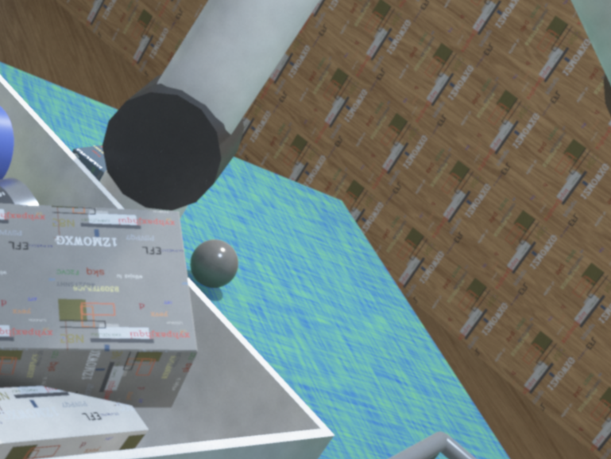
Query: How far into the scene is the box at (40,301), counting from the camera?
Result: 661 mm.
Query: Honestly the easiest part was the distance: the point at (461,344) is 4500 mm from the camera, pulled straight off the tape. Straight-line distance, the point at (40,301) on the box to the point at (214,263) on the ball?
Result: 487 mm.
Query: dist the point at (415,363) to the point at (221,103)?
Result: 484 mm.
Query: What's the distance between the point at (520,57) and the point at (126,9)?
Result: 1692 mm.
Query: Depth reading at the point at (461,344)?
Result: 4500 mm.
